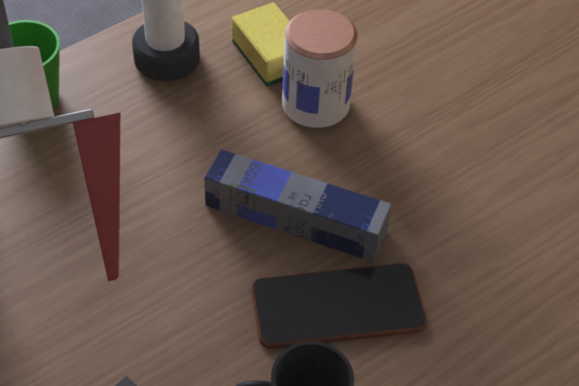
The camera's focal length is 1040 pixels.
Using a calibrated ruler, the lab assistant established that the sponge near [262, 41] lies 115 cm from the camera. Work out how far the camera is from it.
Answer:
115 cm, as you mentioned.
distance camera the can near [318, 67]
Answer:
The camera is 104.5 cm from the can near [318, 67].
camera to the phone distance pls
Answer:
Depth: 96.7 cm.
